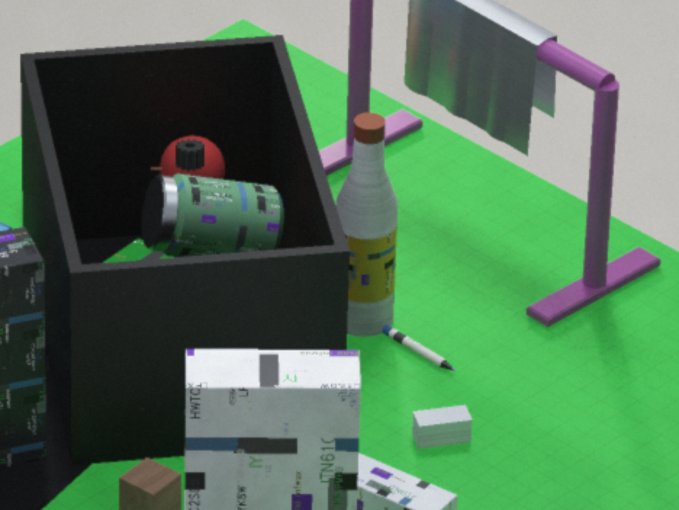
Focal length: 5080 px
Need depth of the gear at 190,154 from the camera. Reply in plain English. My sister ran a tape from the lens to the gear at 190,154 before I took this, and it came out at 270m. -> About 4.92m, going by the photo. Is 270m a typo?
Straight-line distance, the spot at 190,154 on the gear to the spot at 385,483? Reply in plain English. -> I'd say 0.42m.
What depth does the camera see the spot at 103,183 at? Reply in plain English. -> It's 5.05m away.
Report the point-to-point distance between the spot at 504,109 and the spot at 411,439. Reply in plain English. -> I'd say 0.37m.
